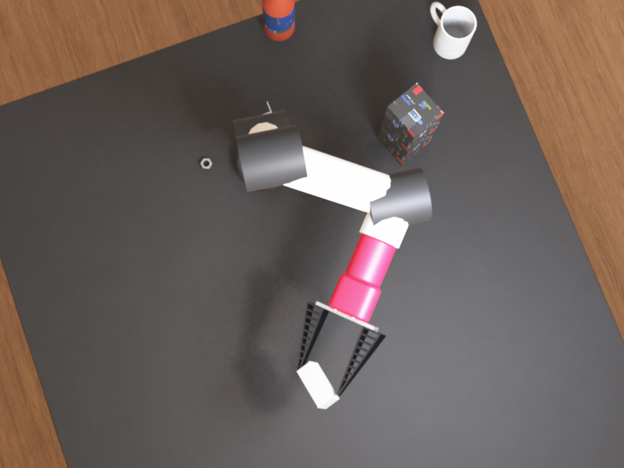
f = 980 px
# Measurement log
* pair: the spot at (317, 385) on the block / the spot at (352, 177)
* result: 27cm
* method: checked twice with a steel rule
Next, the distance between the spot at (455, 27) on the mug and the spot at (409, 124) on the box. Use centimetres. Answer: around 28cm
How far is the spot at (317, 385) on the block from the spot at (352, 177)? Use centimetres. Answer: 27cm
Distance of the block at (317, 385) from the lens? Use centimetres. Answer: around 126cm
